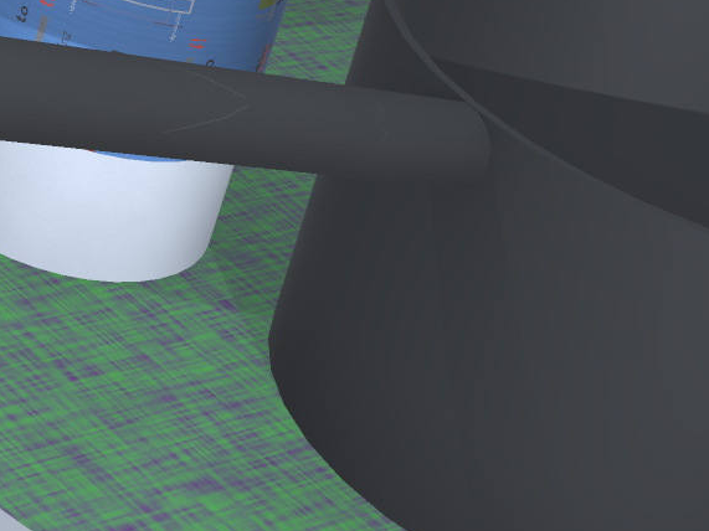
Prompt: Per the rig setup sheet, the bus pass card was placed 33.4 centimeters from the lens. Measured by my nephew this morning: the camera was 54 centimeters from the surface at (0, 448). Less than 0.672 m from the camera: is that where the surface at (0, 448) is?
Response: yes

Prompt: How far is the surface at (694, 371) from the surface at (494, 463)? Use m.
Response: about 0.045 m

